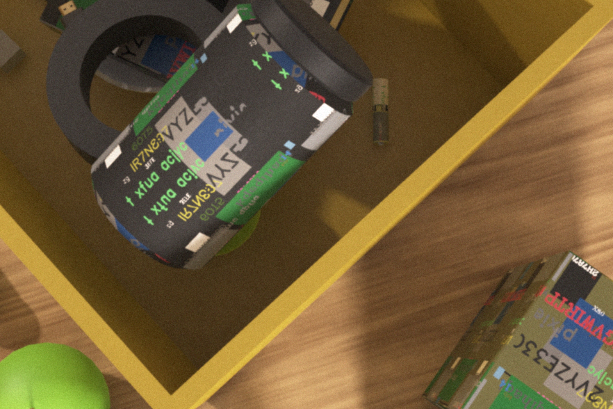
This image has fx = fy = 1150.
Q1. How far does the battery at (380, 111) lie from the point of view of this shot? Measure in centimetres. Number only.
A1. 76.9

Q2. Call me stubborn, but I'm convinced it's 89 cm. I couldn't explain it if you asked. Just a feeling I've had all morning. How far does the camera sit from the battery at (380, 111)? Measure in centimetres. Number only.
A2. 76.9

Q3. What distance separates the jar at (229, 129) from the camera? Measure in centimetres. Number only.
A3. 55.1

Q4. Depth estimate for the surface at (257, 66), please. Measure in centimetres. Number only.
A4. 54.3

